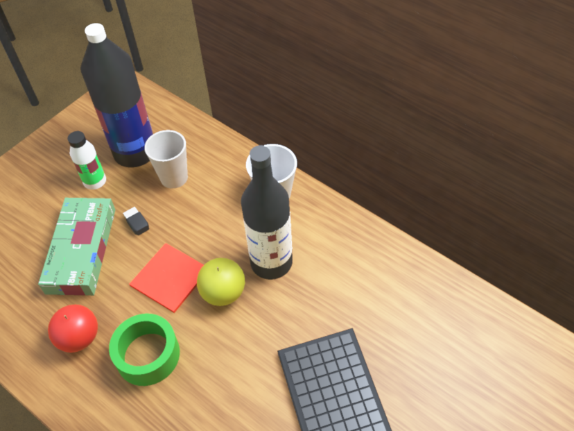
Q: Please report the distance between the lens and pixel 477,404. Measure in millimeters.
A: I'd say 1062 mm.
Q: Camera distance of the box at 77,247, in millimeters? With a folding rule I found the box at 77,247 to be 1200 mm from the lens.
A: Depth: 1200 mm.
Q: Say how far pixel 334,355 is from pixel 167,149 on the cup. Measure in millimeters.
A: It comes to 506 mm.
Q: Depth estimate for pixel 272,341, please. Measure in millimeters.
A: 1126 mm from the camera.
